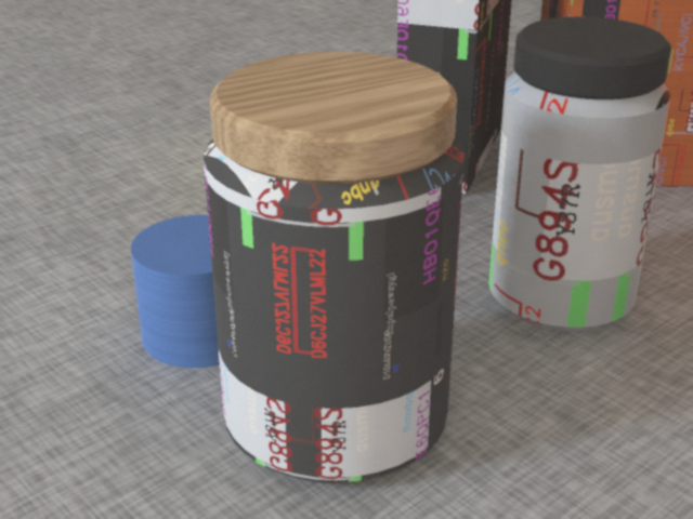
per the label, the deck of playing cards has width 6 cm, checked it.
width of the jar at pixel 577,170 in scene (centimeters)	6
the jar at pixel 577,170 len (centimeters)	12
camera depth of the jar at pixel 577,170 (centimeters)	36
